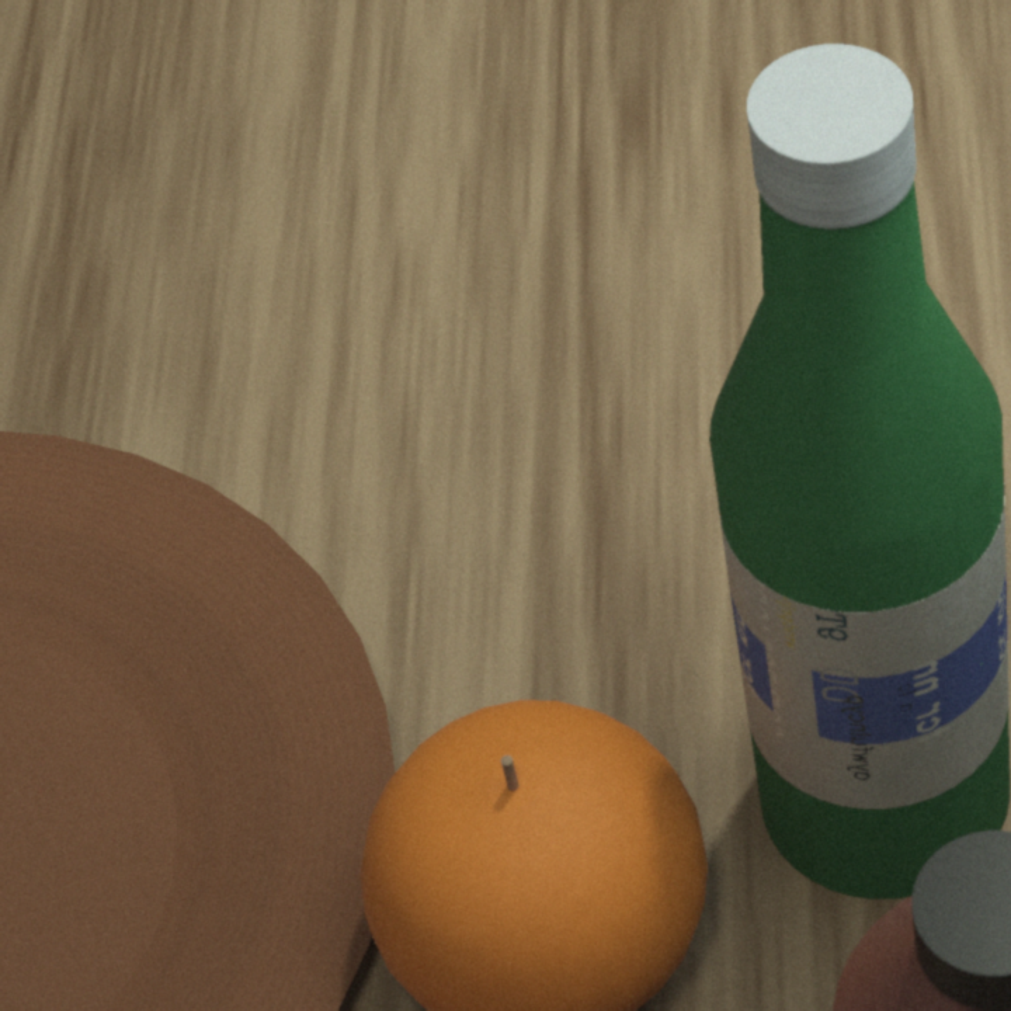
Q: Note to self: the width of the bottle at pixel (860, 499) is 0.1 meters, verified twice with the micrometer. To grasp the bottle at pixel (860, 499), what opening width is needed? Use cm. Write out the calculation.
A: Real size ≈ 10.0 cm (as stated)
No estimate is needed, so the answer is 10.0 cm.
